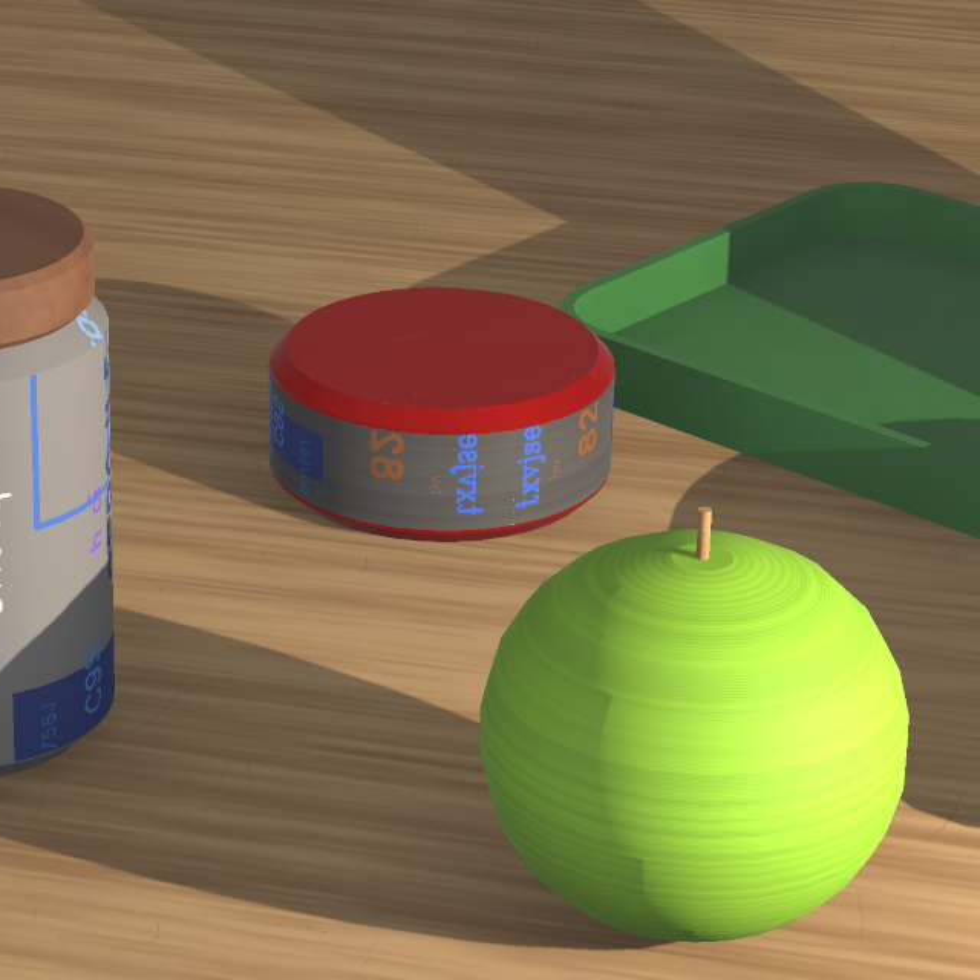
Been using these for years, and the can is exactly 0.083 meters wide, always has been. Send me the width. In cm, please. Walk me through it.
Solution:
Actual size = 8.3 cm (as stated)
There's nothing to calculate: the width is 8.3 cm.
